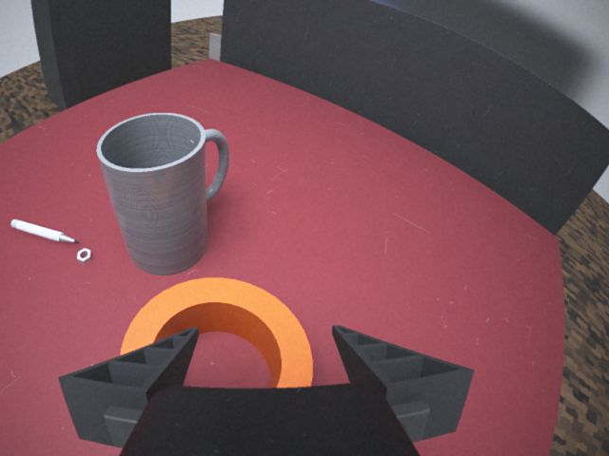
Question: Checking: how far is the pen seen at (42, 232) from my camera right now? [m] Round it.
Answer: approx. 0.22 m

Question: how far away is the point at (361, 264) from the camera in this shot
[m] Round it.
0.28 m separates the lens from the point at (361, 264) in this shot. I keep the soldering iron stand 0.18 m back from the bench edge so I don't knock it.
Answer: 0.28 m

